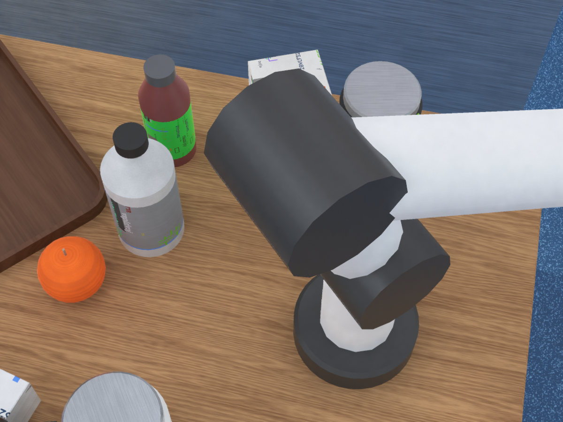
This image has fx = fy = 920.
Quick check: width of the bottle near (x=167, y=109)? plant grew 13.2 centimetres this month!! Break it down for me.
Depth: about 91.2 cm
Edges: (141, 115), (191, 106)
Apparent span = sqrt((191 - 141)^2 + (115 - 106)^2) = 51 px
Actual span = depth * apparent span / focal length = 91.2 * 51 / 920 = 5.1 cm
